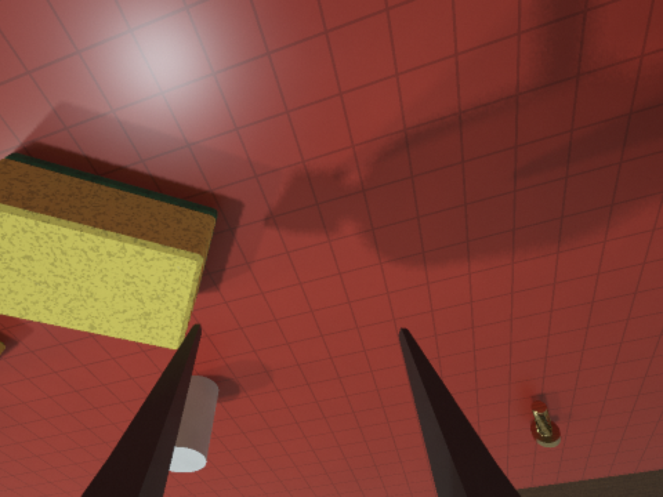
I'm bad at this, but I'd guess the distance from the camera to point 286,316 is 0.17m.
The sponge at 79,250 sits 0.132m from the camera.
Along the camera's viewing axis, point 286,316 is 0.219m out.
